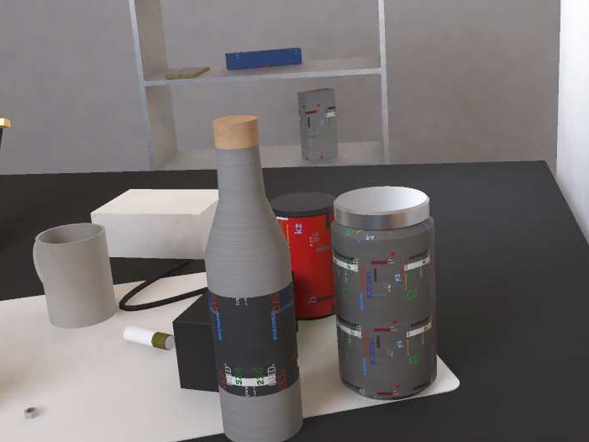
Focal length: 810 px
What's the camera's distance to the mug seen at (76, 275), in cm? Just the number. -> 79.1
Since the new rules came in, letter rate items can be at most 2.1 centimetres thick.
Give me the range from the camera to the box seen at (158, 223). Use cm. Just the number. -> 97.5
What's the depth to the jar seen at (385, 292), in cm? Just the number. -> 59.6
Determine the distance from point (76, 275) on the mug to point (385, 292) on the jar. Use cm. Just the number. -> 34
